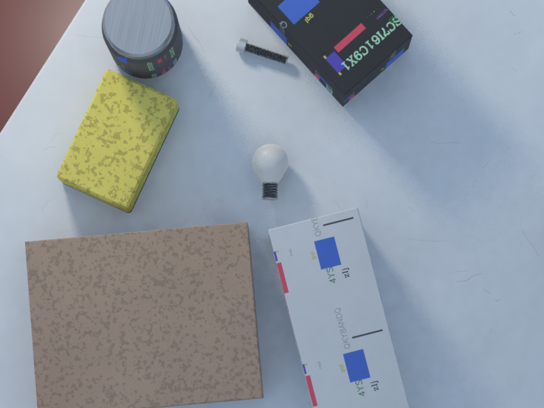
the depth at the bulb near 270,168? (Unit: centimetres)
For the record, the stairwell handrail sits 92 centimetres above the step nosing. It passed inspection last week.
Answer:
161
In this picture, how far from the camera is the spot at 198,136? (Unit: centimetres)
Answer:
164
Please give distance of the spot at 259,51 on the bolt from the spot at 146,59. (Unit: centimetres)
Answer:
12
